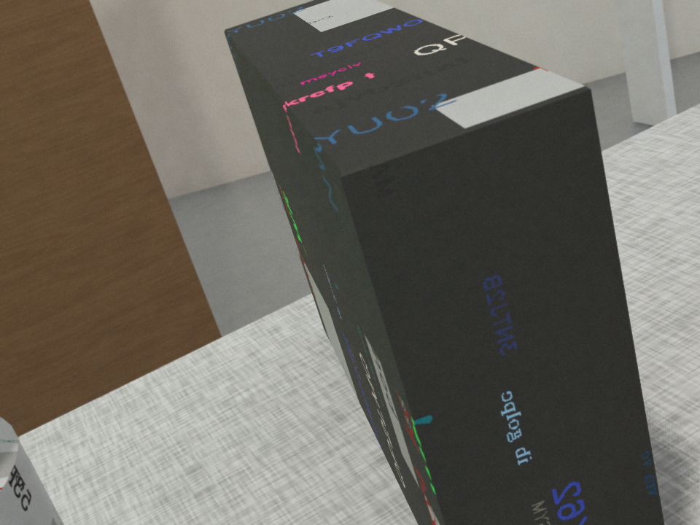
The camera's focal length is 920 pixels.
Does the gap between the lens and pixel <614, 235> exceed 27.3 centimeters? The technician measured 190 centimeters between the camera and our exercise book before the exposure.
No
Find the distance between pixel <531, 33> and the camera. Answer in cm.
Roughly 311.5 centimeters.
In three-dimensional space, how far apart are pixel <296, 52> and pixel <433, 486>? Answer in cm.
That's roughly 15.4 centimeters.
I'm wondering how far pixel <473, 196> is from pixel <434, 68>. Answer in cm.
About 5.6 centimeters, straight-line.
